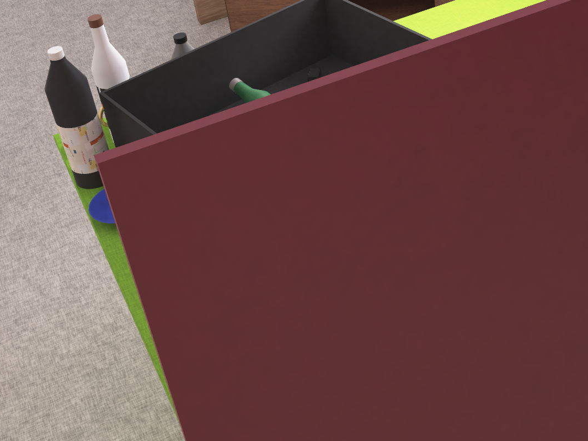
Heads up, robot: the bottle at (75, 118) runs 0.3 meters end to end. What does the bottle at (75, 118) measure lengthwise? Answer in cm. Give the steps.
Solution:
True size: about 30.0 cm (your figure)
No estimate is needed, so the answer is 30.0 cm.
